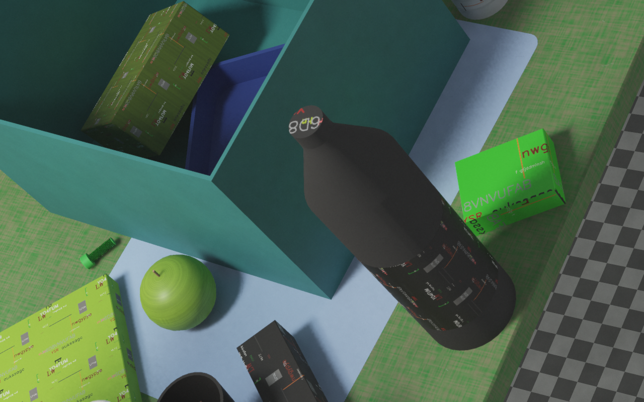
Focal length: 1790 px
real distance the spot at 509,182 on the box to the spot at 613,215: 1.1 meters
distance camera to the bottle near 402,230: 1.4 meters
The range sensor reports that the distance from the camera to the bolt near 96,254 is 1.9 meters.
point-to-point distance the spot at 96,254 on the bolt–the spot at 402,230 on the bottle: 0.5 meters
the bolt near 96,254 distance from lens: 1.9 meters
